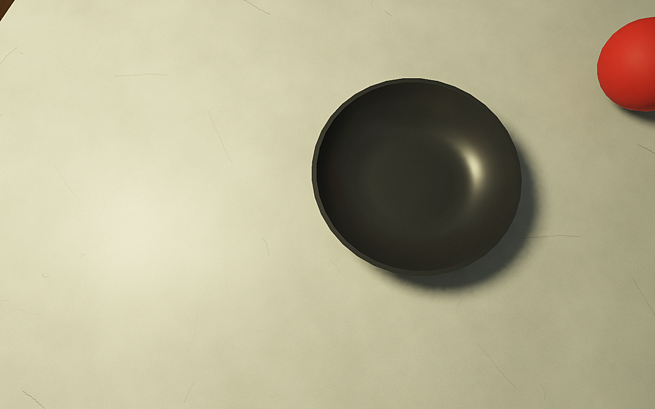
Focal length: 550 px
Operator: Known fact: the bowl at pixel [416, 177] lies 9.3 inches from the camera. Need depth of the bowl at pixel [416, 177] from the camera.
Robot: 9.3 inches
